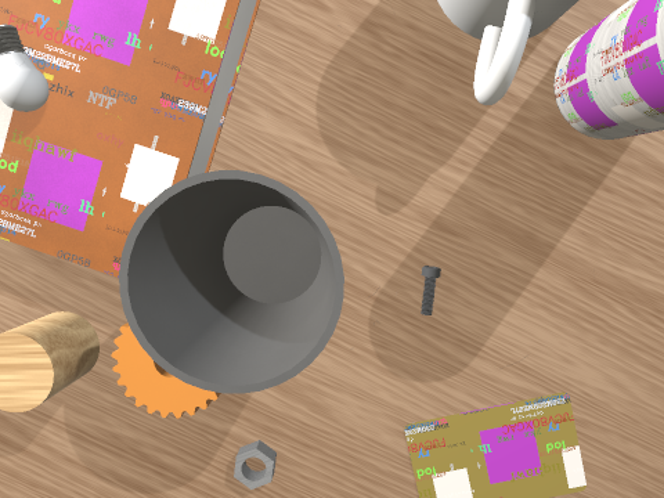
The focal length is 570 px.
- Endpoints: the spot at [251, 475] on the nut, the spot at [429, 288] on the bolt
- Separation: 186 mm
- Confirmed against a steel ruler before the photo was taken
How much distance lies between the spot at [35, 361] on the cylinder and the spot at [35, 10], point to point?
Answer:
213 mm
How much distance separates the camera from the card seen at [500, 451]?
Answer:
403 mm
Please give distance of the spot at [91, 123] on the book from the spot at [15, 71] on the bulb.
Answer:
47 mm
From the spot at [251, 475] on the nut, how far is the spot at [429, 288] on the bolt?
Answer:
186 mm
